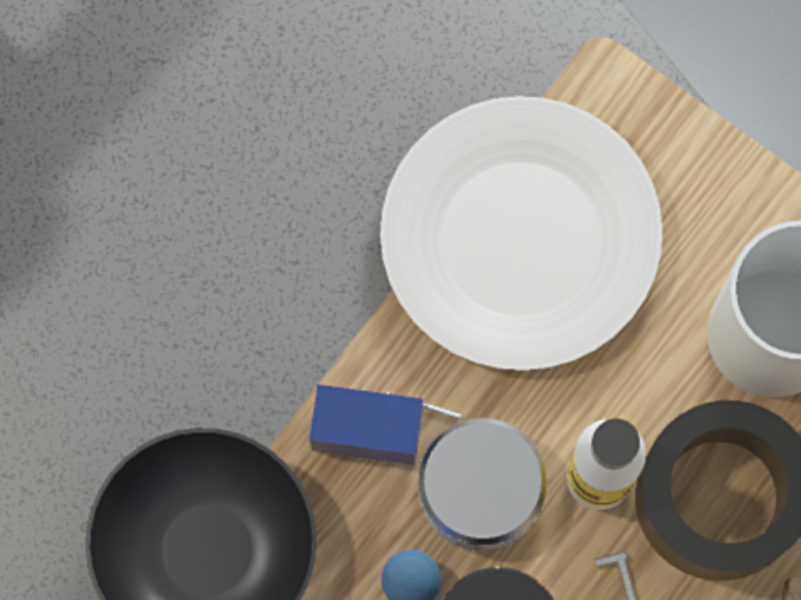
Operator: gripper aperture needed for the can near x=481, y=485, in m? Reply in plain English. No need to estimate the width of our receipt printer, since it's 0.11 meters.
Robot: 0.08 meters, roughly.
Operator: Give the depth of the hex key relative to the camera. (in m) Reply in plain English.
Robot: Roughly 1.41 meters.
